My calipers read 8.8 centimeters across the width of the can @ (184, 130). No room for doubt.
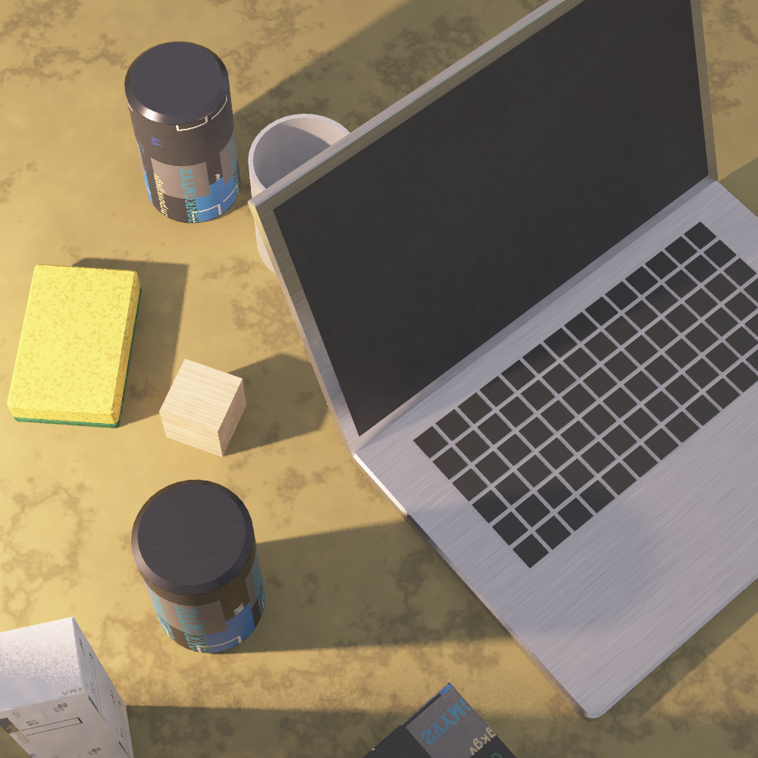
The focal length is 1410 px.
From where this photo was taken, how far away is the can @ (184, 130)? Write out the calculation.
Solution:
True span = 8.8 cm (as stated)
Opposite edges: (136, 138), (234, 126)
Span in the image = √((234 - 136)² + (138 - 126)²) = 99 px
Depth = focal length × true span / span in the image = 1410 × 8.8 / 99 = 125.3 cm
